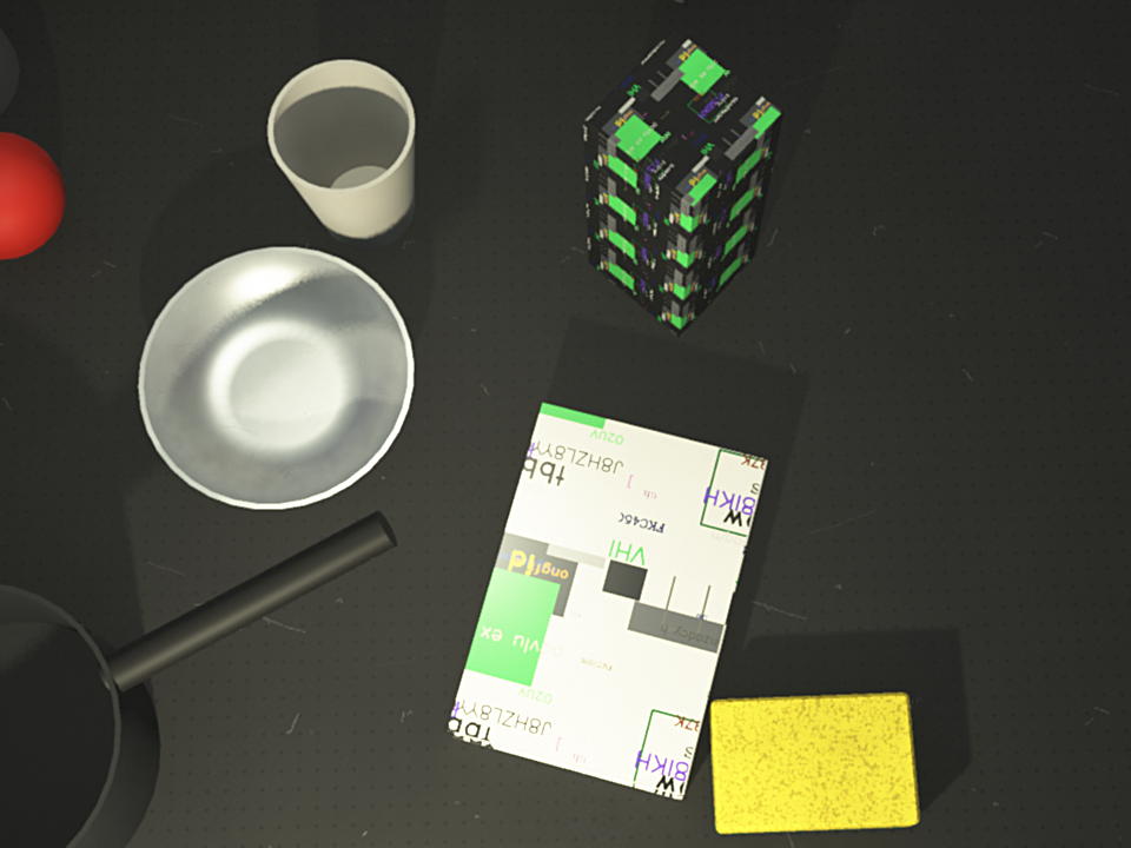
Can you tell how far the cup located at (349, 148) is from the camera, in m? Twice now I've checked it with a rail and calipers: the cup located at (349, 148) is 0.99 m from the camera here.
0.99 m.
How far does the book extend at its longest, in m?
0.181 m.
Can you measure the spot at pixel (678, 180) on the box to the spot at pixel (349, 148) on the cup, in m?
Straight line: 0.253 m.
